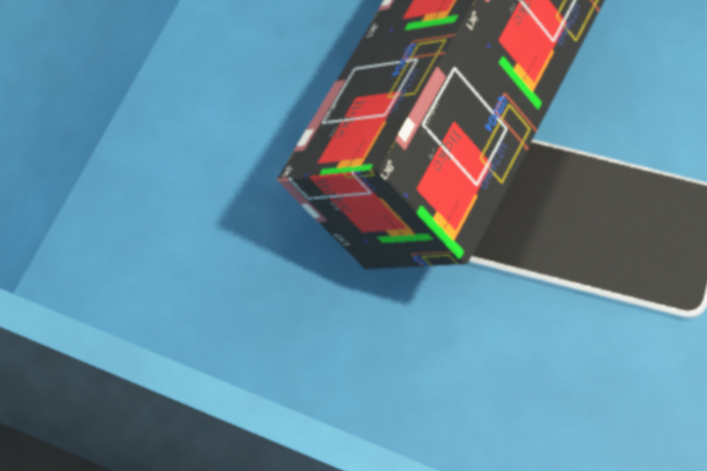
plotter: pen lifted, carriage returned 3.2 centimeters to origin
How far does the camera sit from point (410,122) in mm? 853 mm
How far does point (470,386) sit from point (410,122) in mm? 149 mm
